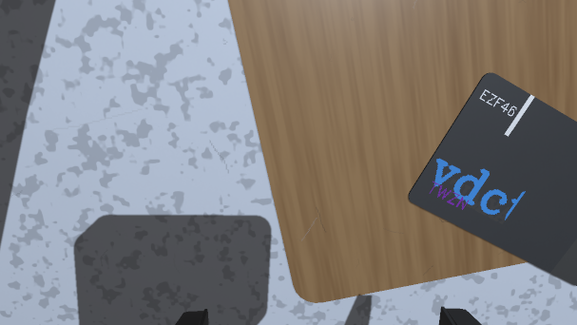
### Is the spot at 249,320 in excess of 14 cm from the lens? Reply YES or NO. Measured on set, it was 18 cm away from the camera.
YES

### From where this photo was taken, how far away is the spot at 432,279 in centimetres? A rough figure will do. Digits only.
18

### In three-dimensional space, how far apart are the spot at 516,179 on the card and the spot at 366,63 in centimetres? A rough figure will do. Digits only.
9

